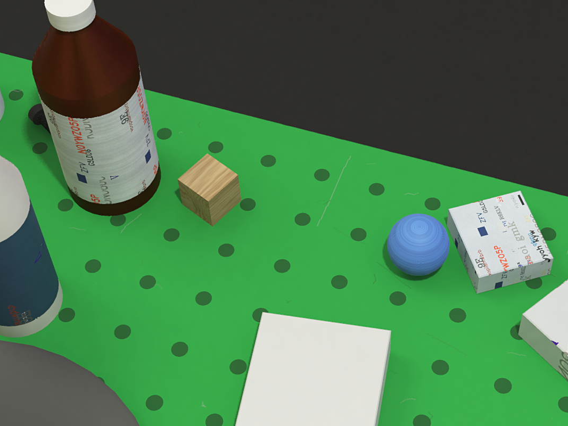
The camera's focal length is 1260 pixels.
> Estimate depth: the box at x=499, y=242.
About 86.4 centimeters.
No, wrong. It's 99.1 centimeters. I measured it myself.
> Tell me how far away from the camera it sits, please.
That's 99.1 centimeters.
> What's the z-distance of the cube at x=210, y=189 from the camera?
Depth: 102.2 centimeters.
